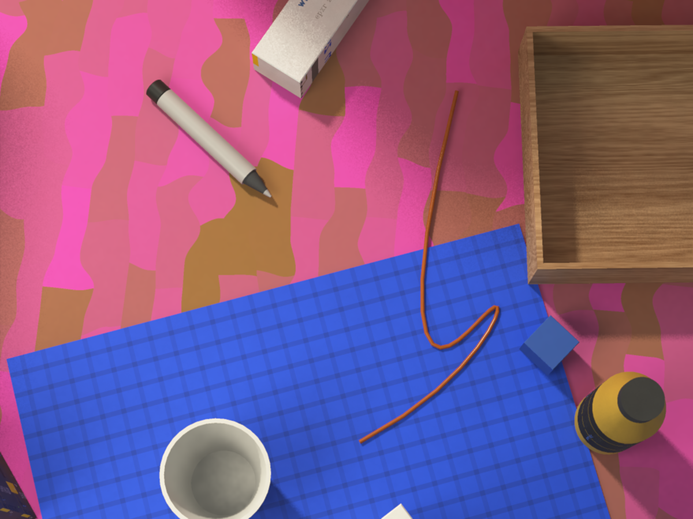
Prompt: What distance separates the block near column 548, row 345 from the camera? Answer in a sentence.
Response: The range from the camera to the block near column 548, row 345 is 110 cm.

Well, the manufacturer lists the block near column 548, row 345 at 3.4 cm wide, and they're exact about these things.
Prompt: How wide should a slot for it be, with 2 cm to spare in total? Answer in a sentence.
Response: That would be 5.4 cm.

